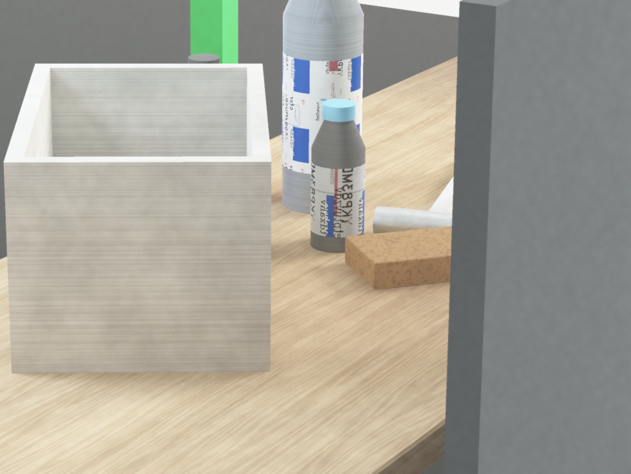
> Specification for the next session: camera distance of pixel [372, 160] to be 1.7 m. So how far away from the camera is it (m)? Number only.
2.18
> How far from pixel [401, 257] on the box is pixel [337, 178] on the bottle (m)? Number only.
0.11
